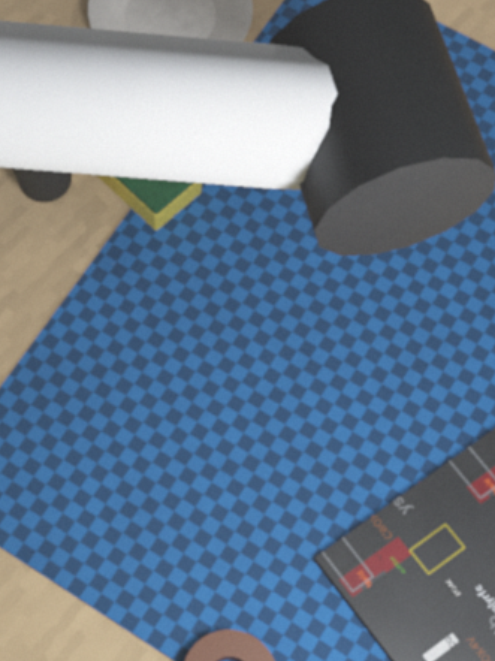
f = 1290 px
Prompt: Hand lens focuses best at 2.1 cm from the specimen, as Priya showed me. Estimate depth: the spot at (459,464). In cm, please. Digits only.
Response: 103

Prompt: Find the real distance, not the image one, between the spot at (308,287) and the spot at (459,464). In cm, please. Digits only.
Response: 19.2

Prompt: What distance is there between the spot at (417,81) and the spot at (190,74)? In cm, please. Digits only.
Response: 10.9

